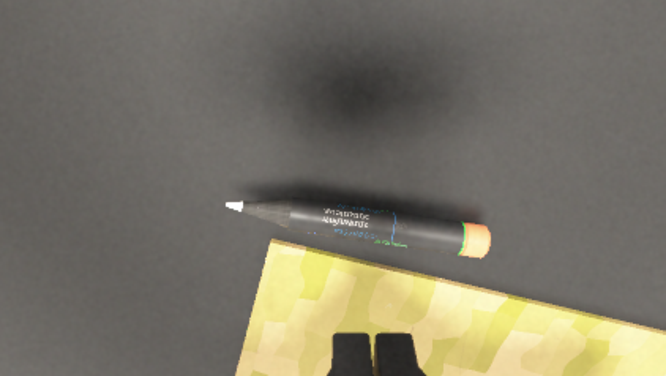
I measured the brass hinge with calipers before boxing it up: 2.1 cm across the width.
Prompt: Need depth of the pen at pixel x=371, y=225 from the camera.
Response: Around 15.6 cm

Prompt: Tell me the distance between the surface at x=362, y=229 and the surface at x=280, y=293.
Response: Around 4.5 cm

